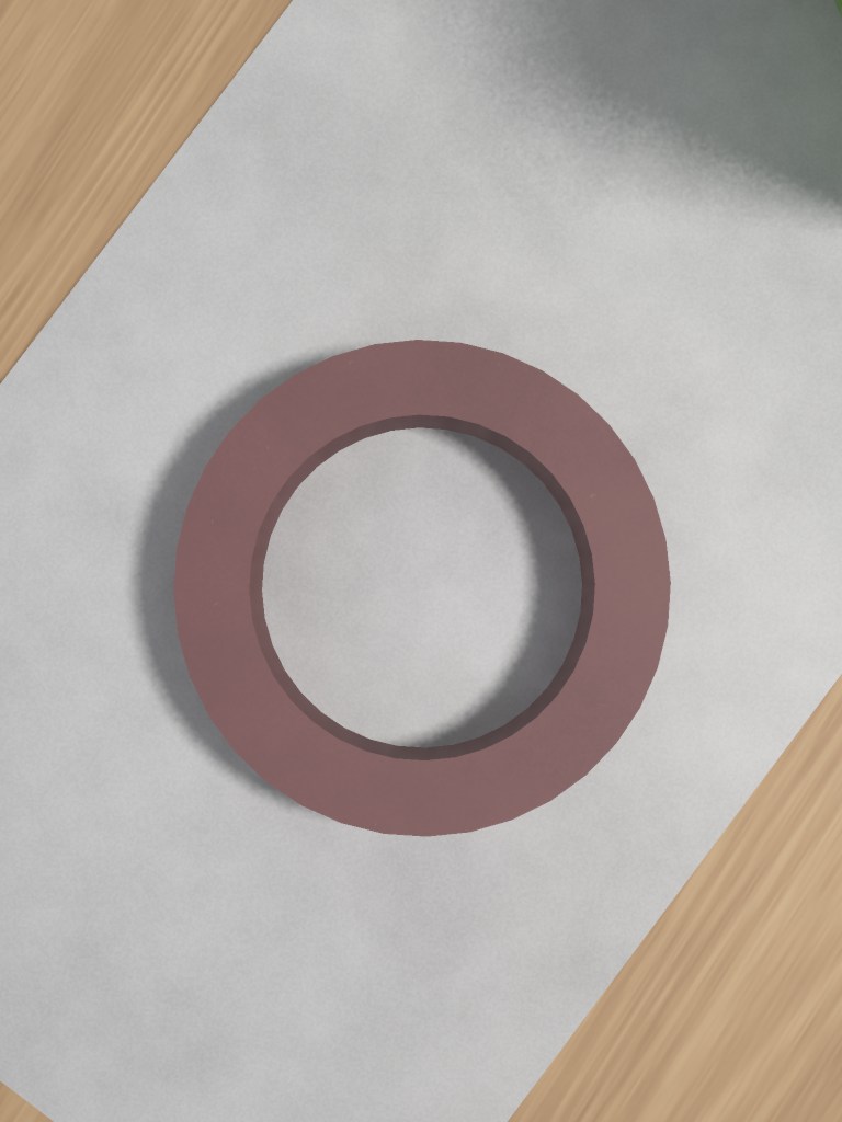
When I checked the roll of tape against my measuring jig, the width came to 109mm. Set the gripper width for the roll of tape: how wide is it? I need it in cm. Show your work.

Physical span ≈ 10.9 cm, as given
Answer: 10.9 cm
